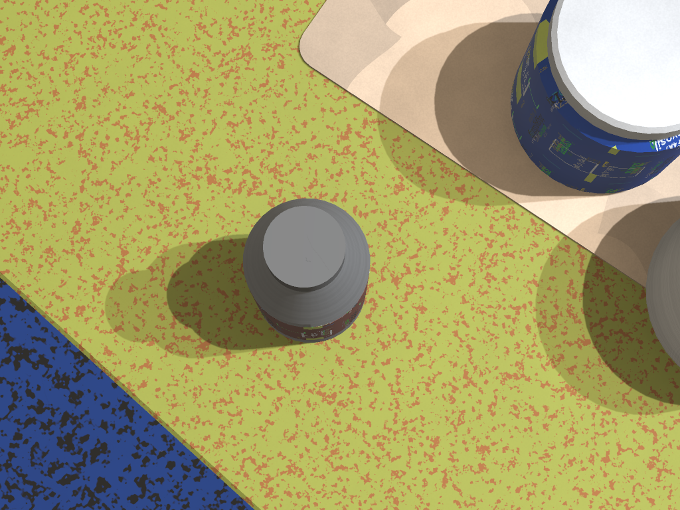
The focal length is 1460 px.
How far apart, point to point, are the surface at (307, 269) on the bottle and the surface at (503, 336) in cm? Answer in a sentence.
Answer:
My estimate is 14.9 cm.
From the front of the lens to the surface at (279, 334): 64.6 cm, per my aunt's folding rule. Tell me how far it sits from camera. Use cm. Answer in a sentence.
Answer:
That's given as 64.6 cm.
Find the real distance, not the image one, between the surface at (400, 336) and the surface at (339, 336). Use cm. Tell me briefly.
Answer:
Straight line: 2.7 cm.
